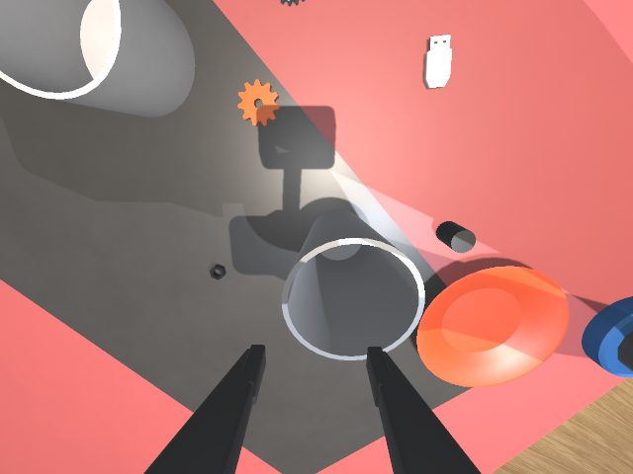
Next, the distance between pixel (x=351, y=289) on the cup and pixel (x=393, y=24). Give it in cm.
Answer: Around 19.9 centimetres.
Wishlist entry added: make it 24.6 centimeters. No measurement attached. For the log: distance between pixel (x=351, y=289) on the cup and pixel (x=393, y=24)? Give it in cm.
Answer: Around 19.9 centimetres, point to point.
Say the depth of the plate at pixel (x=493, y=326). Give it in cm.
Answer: 26.1 centimetres.
